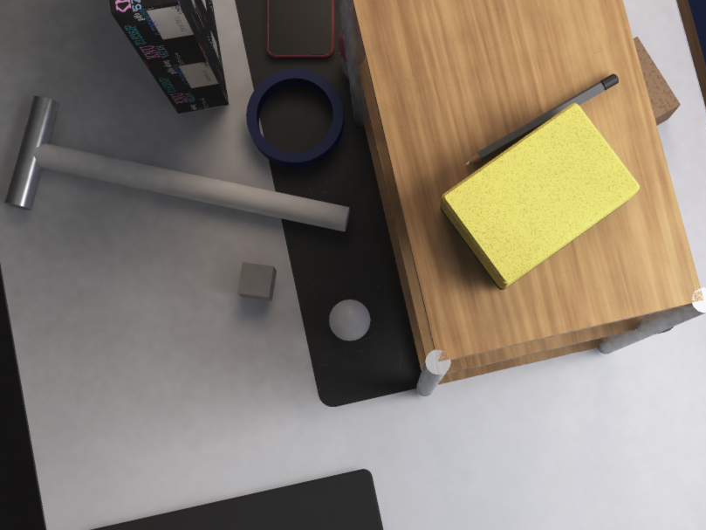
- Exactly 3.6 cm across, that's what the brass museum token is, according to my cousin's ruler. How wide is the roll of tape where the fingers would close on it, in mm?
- The true width of the roll of tape is 94 mm.
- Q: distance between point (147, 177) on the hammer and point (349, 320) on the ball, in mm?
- Between point (147, 177) on the hammer and point (349, 320) on the ball, the distance is 244 mm.
